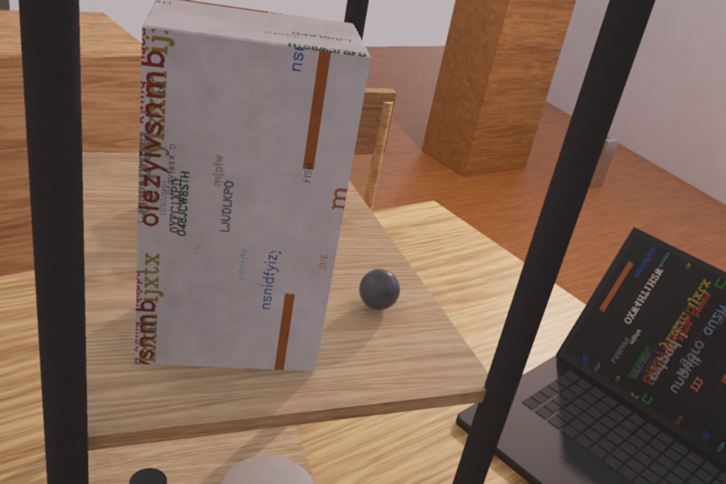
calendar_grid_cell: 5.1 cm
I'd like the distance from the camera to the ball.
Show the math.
Physical size ≈ 2.4 cm
Edge pixels: (359, 289), (399, 289)
Size in pixels = 399 - 359 = 40 px
Focal length ≈ 720 px
Depth = focal length * physical size / size in pixels = 720 * 2.4 / 40 = 43.2 cm
